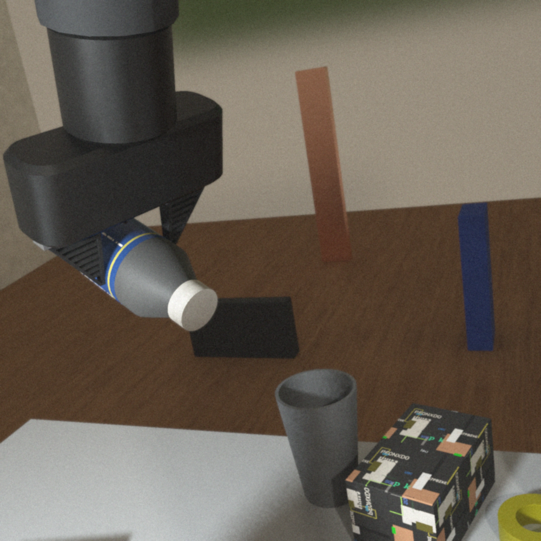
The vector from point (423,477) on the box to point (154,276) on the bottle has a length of 26.1 centimetres.
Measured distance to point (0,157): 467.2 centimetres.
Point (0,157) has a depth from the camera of 467.2 centimetres.
